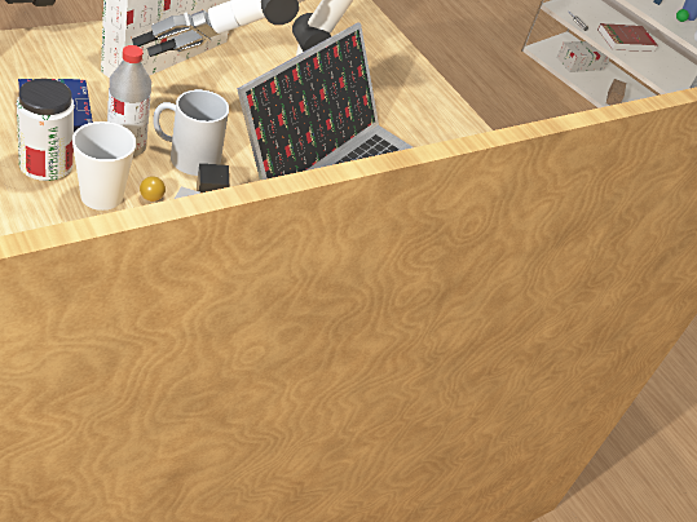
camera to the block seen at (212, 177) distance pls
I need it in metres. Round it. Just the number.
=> 1.4
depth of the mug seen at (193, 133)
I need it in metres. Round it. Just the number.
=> 1.4
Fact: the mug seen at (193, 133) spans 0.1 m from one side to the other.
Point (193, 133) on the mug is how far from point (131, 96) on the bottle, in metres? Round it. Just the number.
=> 0.1
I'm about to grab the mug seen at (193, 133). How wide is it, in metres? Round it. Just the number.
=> 0.1
